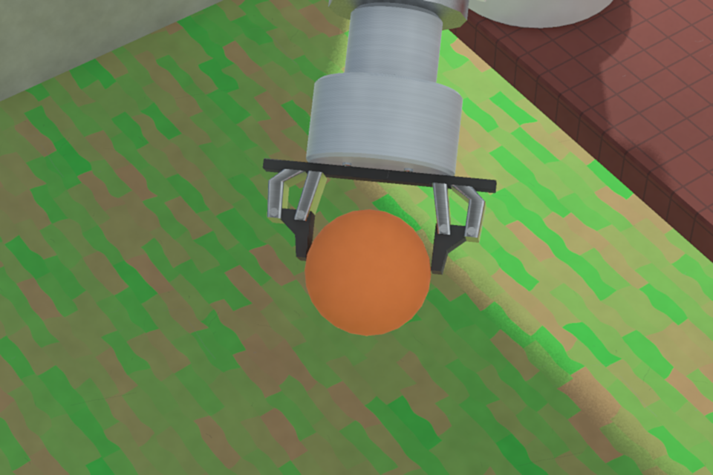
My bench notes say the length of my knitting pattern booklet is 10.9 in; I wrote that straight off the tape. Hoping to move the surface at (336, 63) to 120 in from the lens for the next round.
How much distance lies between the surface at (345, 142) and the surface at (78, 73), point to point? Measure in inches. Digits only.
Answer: 66.2
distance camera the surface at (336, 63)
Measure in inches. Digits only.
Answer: 100.3
